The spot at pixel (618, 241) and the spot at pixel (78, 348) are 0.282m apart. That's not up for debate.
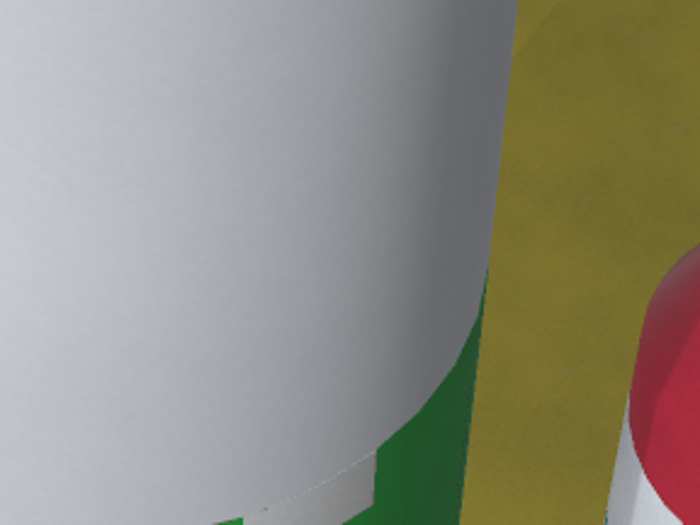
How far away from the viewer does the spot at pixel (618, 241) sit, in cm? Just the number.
47.7
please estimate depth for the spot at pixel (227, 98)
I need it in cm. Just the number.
18.9
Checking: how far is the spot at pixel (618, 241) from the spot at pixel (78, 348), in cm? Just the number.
28.2
